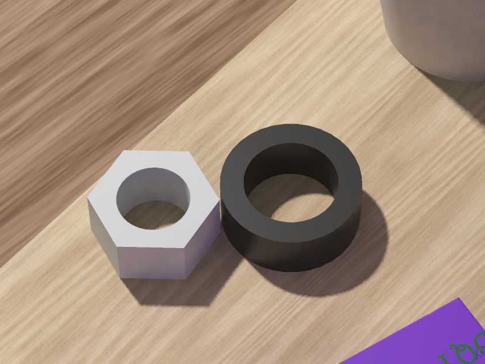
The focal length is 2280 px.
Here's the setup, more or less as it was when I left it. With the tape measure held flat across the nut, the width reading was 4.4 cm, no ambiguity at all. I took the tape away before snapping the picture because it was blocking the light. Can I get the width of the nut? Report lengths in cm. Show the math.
Actual size = 4.4 cm, as given
Answer: 4.4 cm
